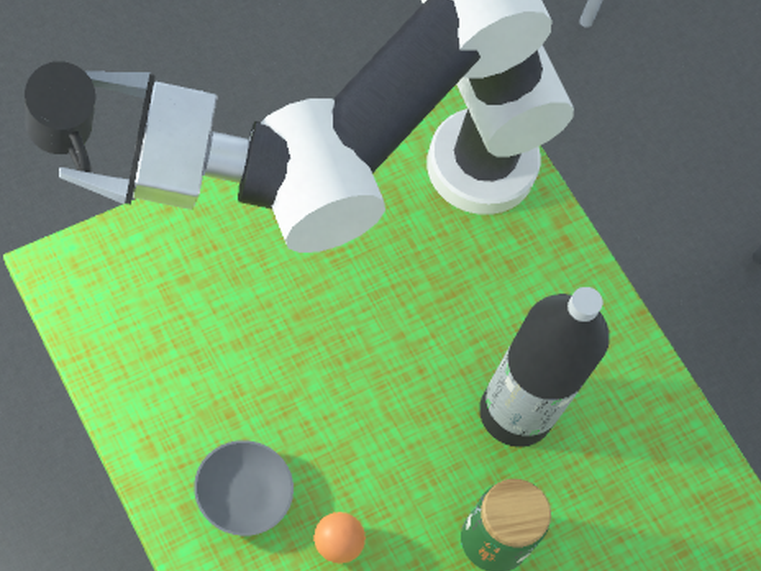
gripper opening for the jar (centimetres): 7
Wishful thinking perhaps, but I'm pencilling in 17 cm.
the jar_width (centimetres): 7
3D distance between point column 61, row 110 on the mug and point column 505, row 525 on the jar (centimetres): 63
